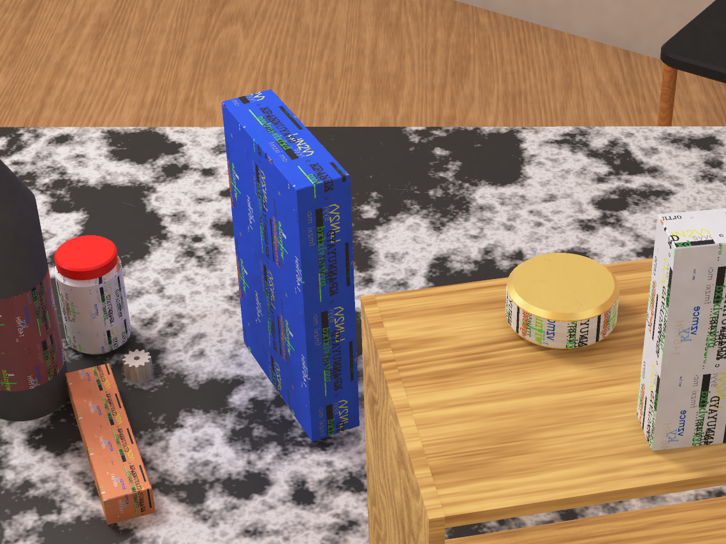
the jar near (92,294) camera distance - 1.56 m.
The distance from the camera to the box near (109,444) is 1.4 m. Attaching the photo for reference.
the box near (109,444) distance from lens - 1.4 m.
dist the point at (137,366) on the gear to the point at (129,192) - 0.362 m.
